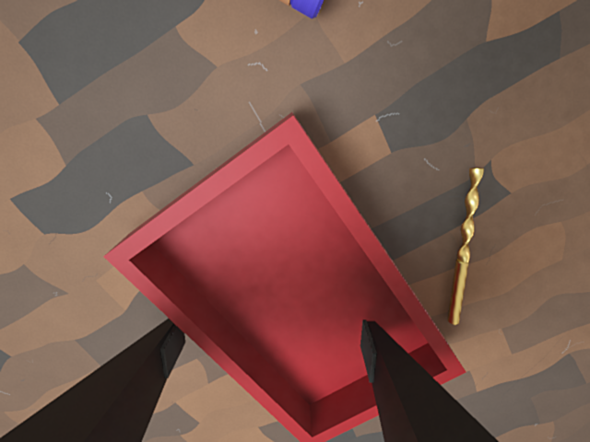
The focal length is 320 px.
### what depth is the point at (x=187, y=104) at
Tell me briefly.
I'd say 4.5 in.

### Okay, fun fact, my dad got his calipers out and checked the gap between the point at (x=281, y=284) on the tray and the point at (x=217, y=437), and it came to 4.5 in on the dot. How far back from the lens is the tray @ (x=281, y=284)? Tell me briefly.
5.8 in.

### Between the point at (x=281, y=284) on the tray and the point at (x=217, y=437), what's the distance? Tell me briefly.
From what you told me, 4.5 in.

